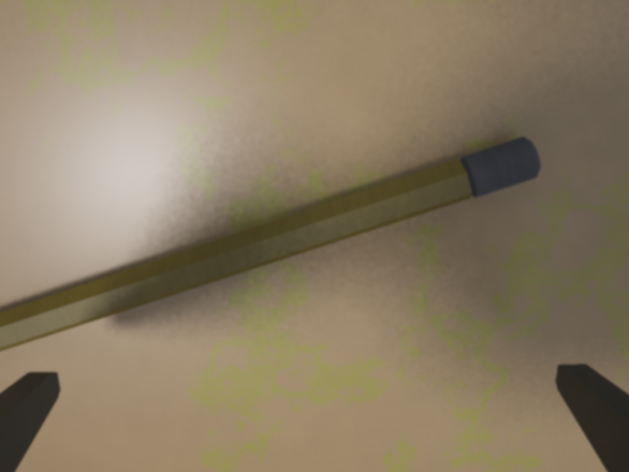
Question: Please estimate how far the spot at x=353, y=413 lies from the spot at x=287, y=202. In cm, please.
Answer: The spot at x=353, y=413 and the spot at x=287, y=202 are 6 cm apart.

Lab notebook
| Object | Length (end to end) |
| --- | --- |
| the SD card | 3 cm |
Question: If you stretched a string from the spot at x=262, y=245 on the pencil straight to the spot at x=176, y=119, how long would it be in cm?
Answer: A straight line from the spot at x=262, y=245 on the pencil to the spot at x=176, y=119 would be 3.3 cm long.

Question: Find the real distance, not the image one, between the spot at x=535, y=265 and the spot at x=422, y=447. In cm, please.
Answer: A string stretched from the spot at x=535, y=265 to the spot at x=422, y=447 would measure 5.8 cm.

